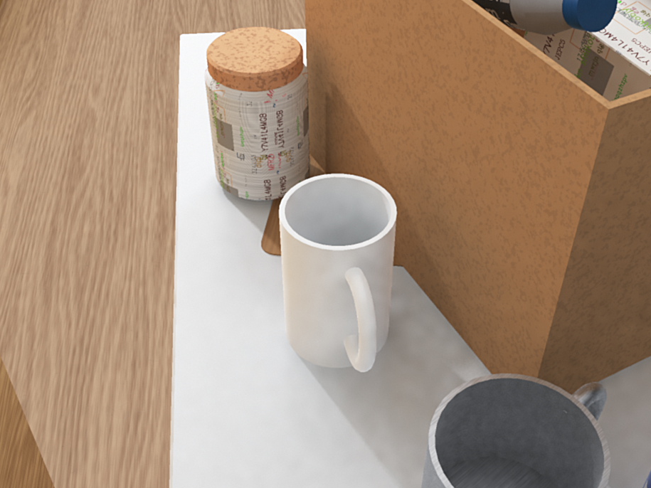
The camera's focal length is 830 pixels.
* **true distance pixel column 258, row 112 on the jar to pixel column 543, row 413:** 29 centimetres
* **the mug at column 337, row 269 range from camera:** 46 centimetres
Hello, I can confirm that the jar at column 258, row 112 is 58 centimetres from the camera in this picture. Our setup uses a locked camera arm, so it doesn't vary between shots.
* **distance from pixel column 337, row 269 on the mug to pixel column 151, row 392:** 128 centimetres
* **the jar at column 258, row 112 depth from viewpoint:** 58 centimetres
